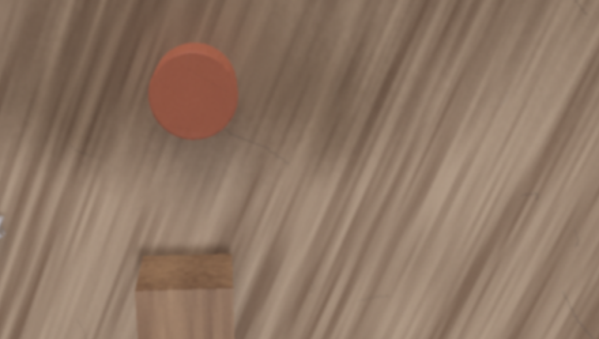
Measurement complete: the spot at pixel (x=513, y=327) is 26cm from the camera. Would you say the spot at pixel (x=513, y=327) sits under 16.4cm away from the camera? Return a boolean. False
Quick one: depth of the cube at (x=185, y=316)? The depth is 22.3cm.
